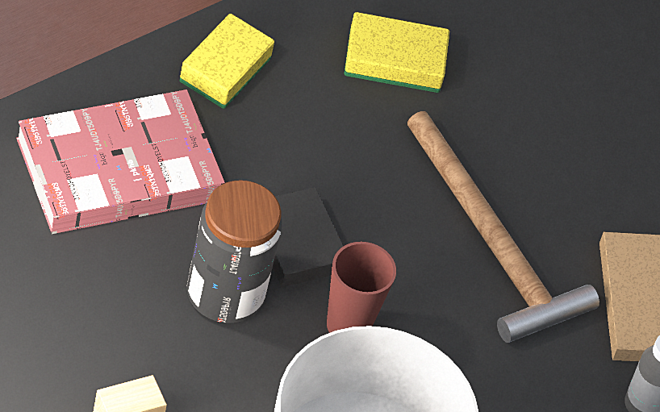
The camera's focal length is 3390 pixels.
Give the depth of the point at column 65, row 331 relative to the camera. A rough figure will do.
That's 3.4 m.
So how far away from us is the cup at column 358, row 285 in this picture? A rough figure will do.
Approximately 3.5 m.
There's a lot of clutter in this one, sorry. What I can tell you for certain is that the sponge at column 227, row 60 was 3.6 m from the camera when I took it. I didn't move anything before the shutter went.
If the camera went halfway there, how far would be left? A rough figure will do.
Going by the figure you gave, it's 1.8 m.
